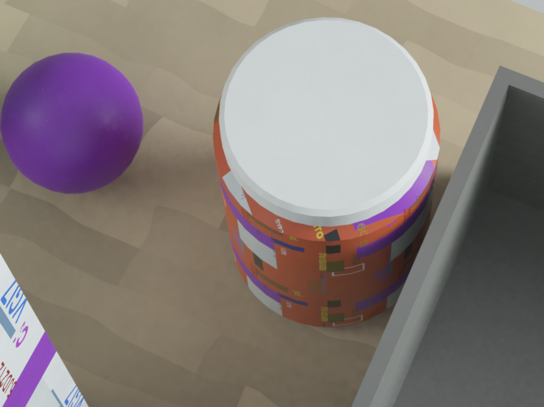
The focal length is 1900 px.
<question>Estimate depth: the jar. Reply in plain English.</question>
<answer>The depth is 26.3 inches.</answer>
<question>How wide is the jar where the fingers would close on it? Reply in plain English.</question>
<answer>Around 3.2 inches, I'd say.</answer>
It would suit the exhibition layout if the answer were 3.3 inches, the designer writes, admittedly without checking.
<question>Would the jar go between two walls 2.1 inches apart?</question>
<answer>No.</answer>
